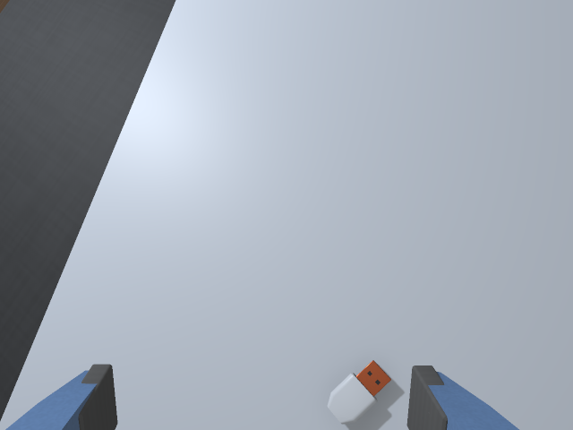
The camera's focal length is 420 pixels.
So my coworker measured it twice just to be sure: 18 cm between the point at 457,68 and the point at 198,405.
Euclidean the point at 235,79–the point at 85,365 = 16 cm.
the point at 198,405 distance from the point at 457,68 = 18 cm.
